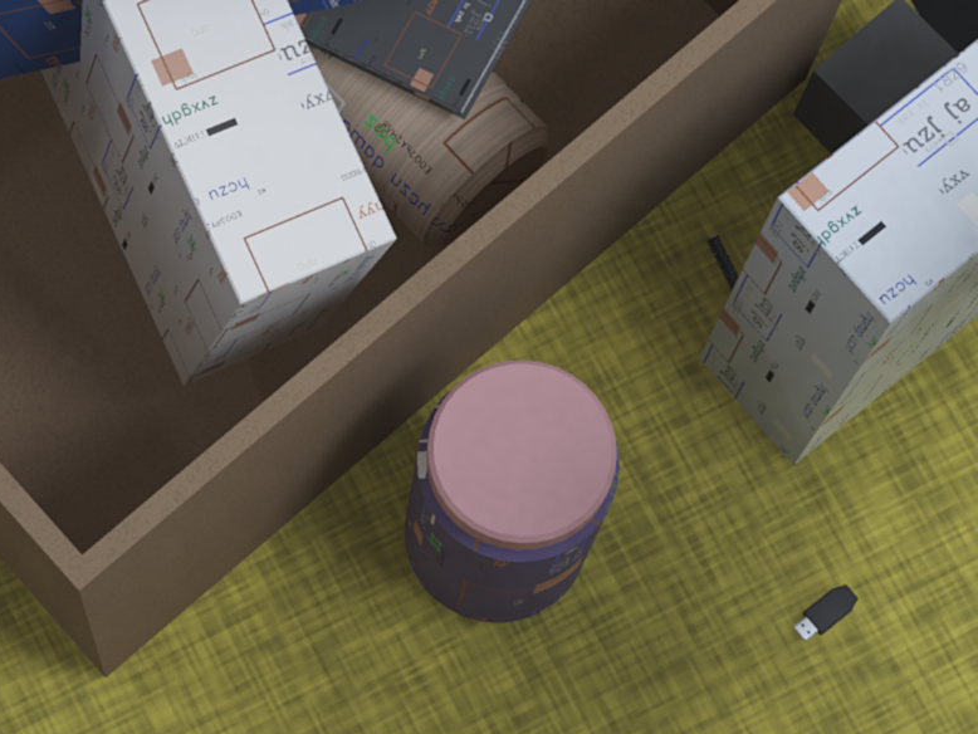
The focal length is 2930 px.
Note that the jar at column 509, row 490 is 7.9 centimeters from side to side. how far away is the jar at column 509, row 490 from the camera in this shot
About 116.2 centimeters
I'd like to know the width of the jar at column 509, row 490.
7.9 centimeters
